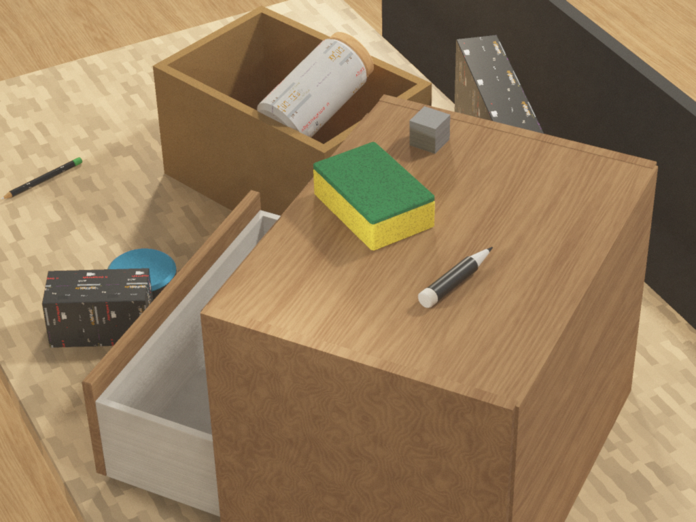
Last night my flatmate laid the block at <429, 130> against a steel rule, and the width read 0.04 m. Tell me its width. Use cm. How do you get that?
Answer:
Actual size = 4.0 cm (given)
So the width is 4.0 cm.
